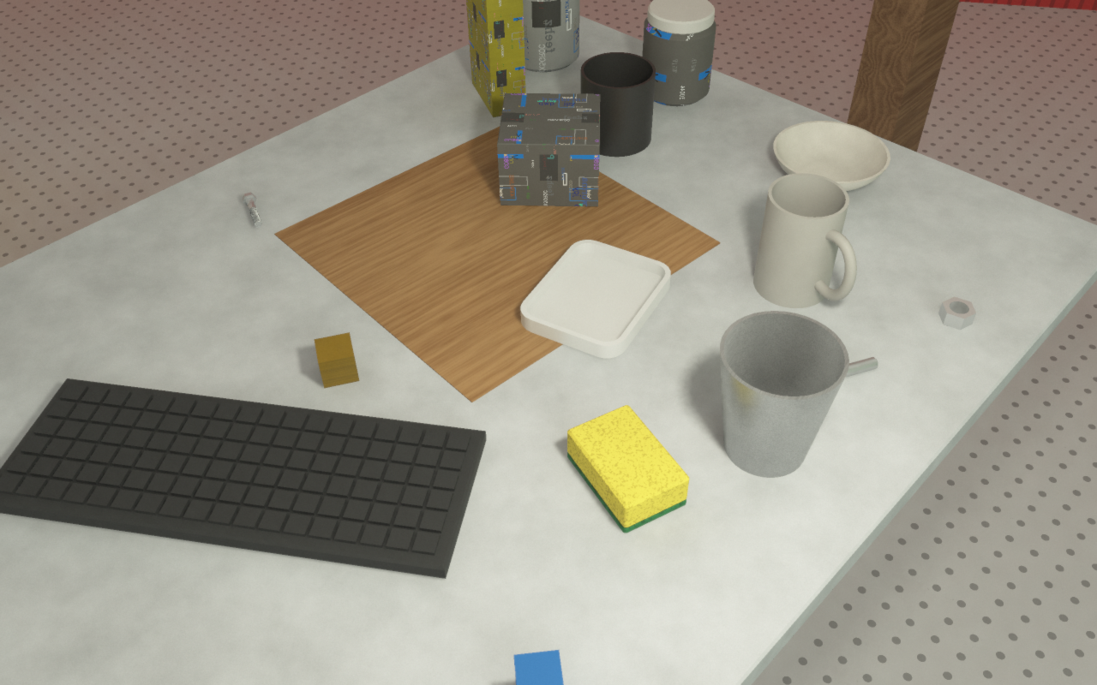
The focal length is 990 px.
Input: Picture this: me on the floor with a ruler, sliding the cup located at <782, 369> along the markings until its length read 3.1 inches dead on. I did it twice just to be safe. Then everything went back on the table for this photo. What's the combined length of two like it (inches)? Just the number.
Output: 6.2
